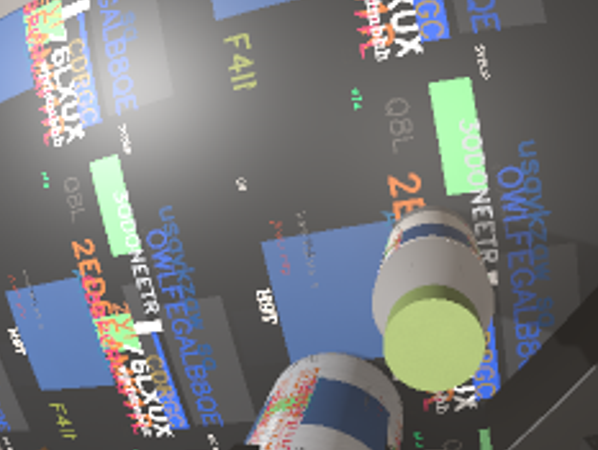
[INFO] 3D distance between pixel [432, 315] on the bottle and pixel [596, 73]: 161 mm.
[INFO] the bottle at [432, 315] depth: 150 mm.
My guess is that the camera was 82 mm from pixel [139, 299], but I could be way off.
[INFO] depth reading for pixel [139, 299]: 305 mm.
